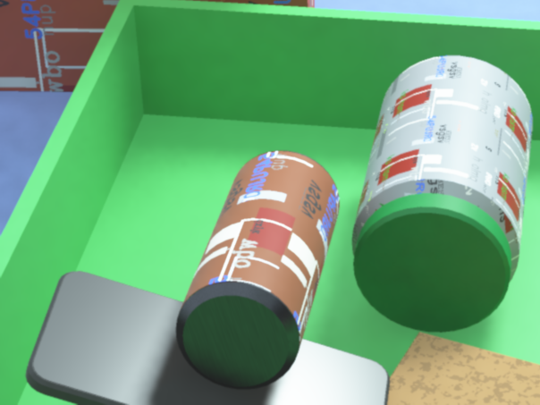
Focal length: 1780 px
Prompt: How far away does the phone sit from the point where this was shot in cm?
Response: The phone sits 75.9 cm from the camera.

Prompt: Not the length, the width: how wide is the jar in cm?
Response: The width of the jar is 7.8 cm.

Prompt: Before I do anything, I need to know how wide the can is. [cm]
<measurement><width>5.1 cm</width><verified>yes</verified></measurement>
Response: Width-wise, the can comes in at 5.1 cm.

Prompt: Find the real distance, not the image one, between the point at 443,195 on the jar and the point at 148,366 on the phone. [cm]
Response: In the real scene, the point at 443,195 on the jar and the point at 148,366 on the phone are separated by 16.3 cm, point to point.

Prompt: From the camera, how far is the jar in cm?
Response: The depth of the jar is 82.5 cm.

